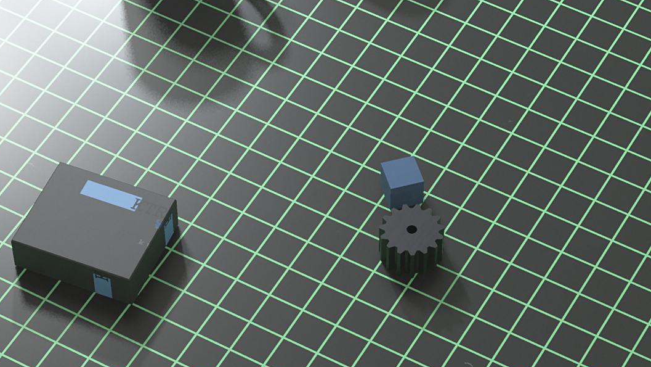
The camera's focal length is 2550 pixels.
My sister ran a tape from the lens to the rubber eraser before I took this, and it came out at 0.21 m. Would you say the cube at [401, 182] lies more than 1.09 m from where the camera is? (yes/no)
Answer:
Yes
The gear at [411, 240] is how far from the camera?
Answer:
1.61 m
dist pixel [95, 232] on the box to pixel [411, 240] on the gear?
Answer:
0.2 m
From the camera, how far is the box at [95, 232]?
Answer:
1.61 m
